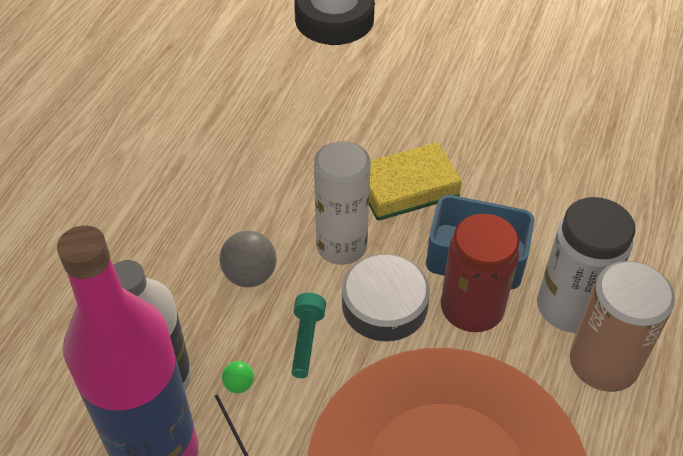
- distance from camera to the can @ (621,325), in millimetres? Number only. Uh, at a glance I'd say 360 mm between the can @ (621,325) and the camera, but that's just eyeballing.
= 762
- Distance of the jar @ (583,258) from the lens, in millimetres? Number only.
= 798
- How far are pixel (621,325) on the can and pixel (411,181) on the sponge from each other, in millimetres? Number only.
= 296
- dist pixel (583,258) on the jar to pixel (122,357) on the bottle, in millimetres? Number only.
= 405
